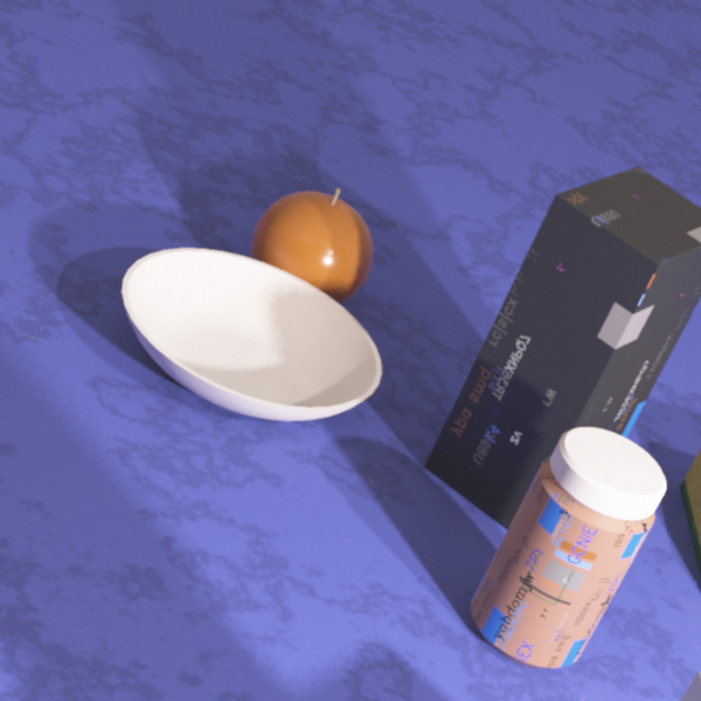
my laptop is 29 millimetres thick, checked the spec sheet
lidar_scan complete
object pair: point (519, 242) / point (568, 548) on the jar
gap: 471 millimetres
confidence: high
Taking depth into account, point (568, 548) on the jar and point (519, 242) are 471 millimetres apart.
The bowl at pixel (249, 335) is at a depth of 1272 millimetres.
